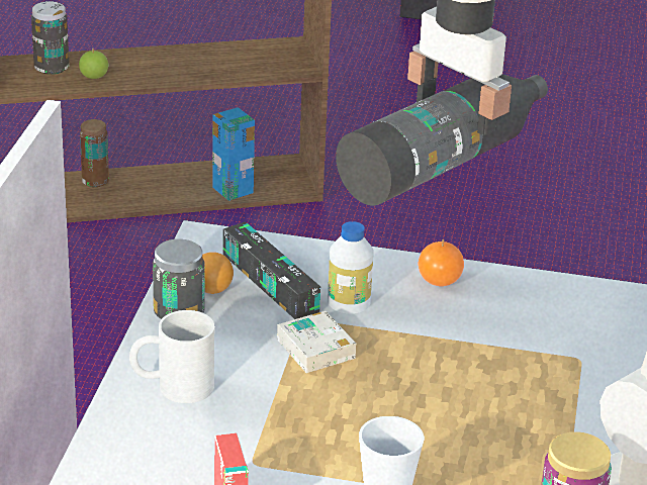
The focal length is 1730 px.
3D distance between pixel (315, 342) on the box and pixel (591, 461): 0.48m
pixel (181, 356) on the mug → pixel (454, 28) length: 0.52m
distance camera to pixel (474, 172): 4.08m
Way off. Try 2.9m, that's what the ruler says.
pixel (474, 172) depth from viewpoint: 2.9m
